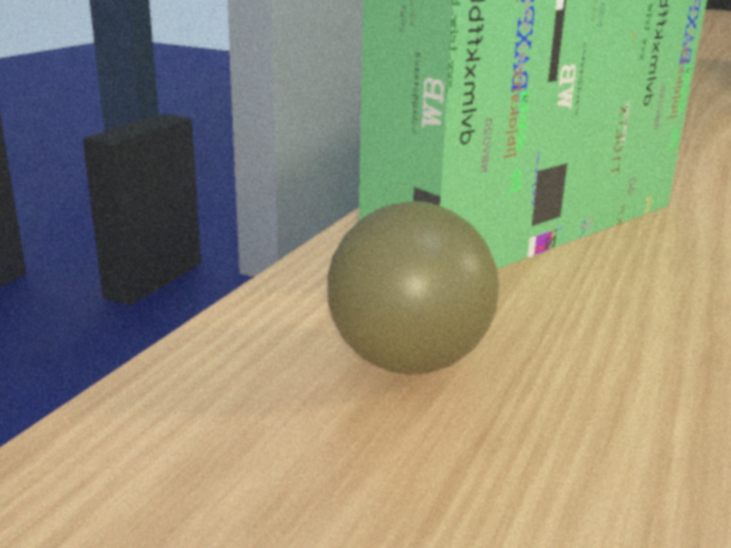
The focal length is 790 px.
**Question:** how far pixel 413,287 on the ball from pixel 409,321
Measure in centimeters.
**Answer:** 1.1 cm

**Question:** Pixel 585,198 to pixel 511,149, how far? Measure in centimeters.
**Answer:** 7.2 cm

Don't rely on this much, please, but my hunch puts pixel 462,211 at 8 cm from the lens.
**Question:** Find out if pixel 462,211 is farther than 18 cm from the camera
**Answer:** Yes

